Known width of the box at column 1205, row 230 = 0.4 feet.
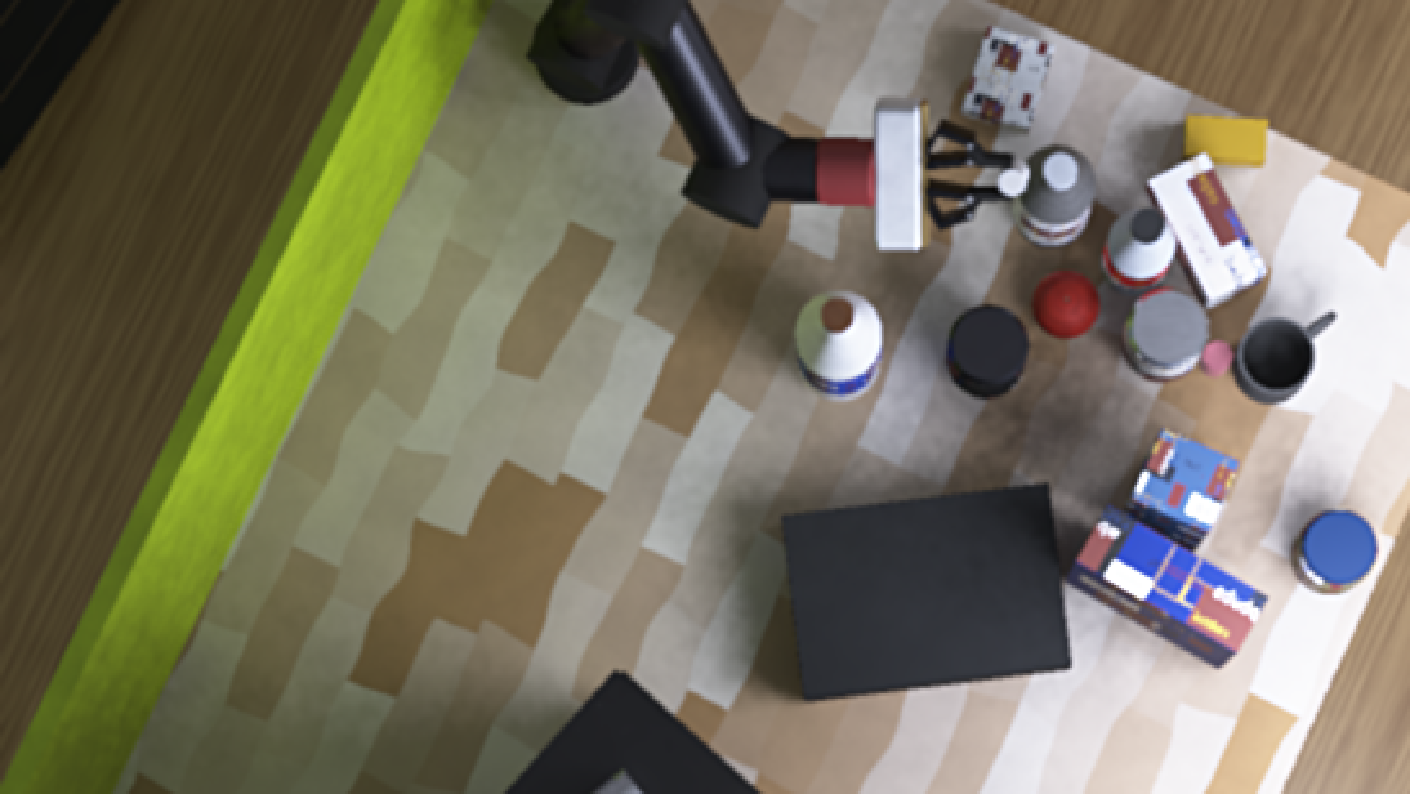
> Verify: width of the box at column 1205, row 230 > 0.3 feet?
yes
